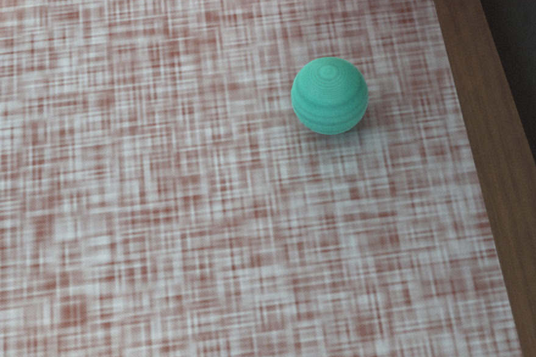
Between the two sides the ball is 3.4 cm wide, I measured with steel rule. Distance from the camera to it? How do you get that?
True span ≈ 3.4 cm, as given
Opposite edges: (291, 95), (368, 95)
Apparent span = 368 - 291 = 77 px
Focal length ≈ 1270 px
Distance = focal length * true span / apparent span = 1270 * 3.4 / 77 = 56.1 cm
